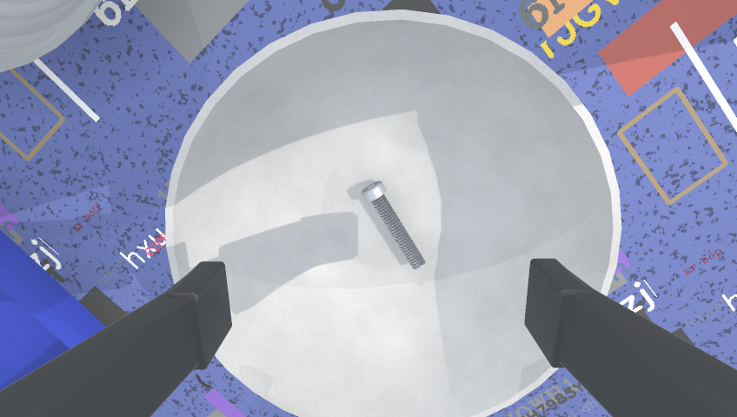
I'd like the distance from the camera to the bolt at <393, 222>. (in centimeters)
Roughly 21.1 centimeters.
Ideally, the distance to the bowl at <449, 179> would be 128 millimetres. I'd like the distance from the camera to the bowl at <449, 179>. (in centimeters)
That's 21.3 centimeters.
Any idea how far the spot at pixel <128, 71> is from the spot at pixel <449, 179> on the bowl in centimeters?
It's about 17 centimeters.
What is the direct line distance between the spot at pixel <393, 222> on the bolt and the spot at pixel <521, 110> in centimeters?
Around 8.1 centimeters.
